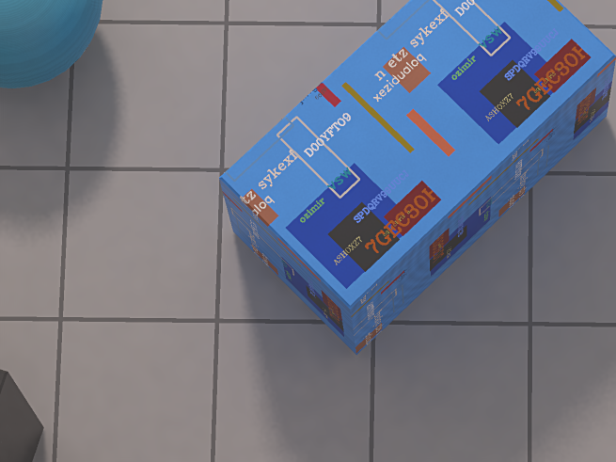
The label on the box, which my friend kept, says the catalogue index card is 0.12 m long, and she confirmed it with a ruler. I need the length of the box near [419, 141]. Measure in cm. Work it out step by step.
Depth ≈ 114.0 cm
Endpoints: (277, 276), (561, 4)
Size in pixels = √((561 - 277)² + (276 - 4)²) = 393 px
Focal length ≈ 3190 px
Physical size = depth · size in pixels / focal length = 114.0 · 393 / 3190 = 14.0 cm
